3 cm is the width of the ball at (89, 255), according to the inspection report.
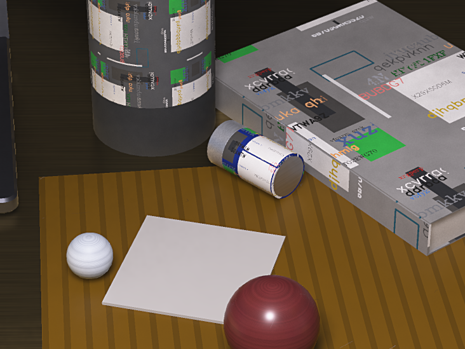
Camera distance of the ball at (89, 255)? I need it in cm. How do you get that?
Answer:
Physical size = 3.0 cm (as stated)
Opposite edges: (67, 255), (112, 255)
Apparent size = 112 - 67 = 45 px
Focal length ≈ 1730 px
Depth = focal length × physical size / apparent size = 1730 × 3.0 / 45 = 115.3 cm
